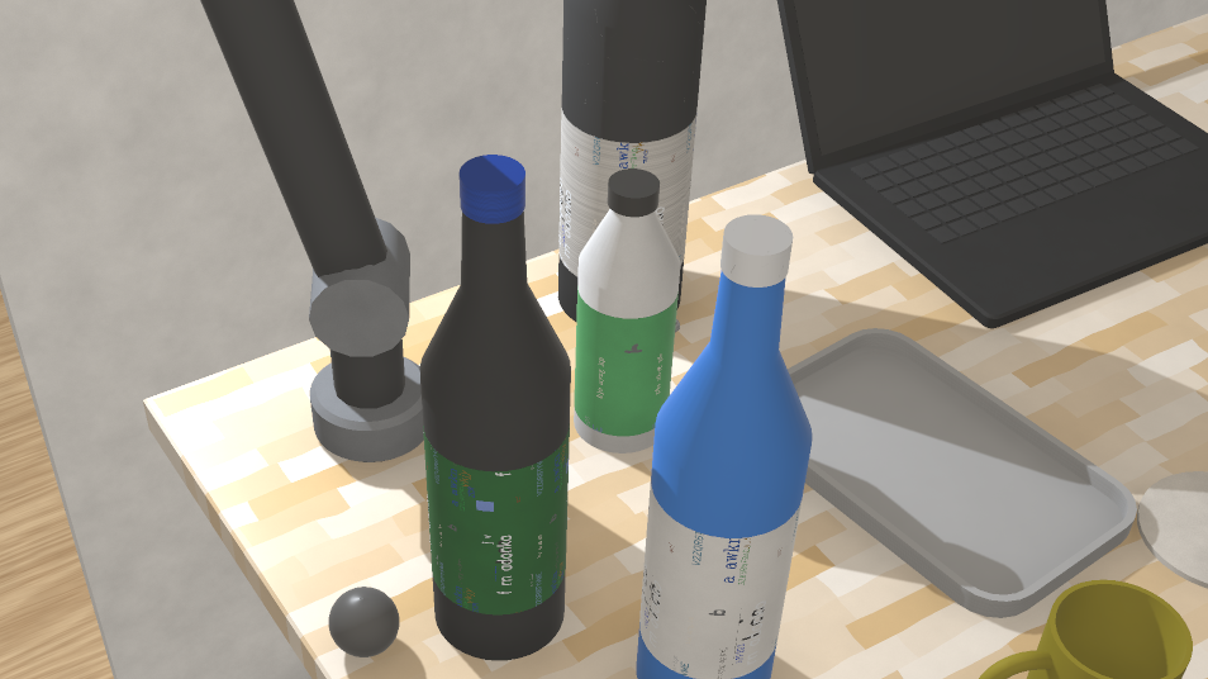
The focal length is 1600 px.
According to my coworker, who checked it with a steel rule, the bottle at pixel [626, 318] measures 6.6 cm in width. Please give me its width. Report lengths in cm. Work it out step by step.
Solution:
Real span = 6.6 cm (your figure)
So the width is 6.6 cm.
